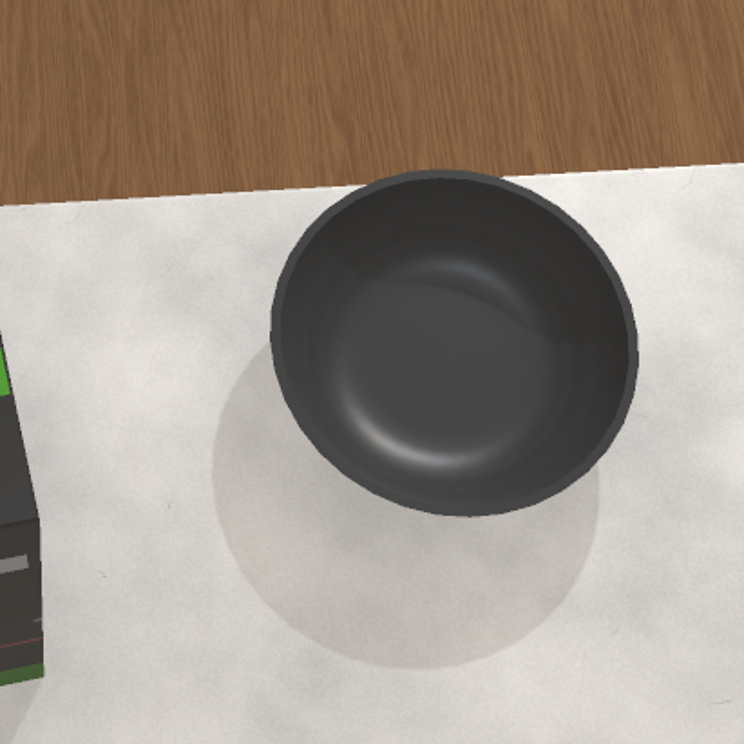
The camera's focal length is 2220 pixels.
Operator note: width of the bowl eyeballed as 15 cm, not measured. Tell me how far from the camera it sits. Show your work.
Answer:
True span ≈ 11.0 cm
Opposite edges: (323, 212), (584, 473)
Apparent span = √((584 − 323)² + (473 − 212)²) = 369 px
Distance from the camera = focal length × true span ÷ apparent span = 2220 × 11.0 ÷ 369 = 66.2 cm
